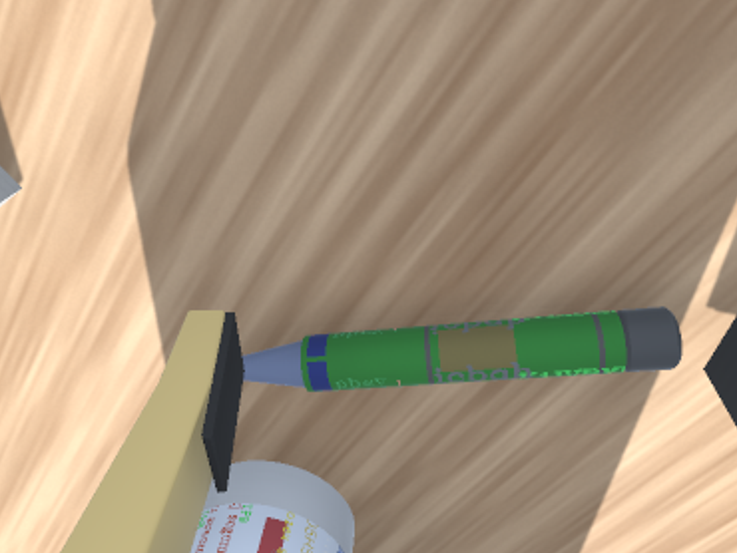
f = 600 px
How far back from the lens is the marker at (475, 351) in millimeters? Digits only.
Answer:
133
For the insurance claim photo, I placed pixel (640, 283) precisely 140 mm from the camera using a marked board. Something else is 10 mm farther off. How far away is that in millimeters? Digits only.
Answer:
150
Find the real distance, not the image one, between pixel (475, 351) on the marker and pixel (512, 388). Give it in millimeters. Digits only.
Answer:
27
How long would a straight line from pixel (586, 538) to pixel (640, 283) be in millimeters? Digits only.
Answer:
89
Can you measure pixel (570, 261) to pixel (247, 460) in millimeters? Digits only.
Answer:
109
